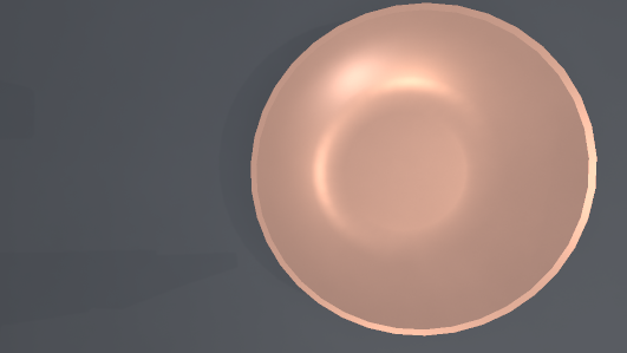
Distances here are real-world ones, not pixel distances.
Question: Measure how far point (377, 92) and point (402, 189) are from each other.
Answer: Approx. 5.5 cm.

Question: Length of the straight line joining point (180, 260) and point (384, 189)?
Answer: Approx. 13.4 cm.

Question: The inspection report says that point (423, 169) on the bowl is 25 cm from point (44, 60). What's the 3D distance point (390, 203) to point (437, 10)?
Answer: Approx. 10 cm.

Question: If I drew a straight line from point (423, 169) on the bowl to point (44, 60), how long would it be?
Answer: 25 cm.

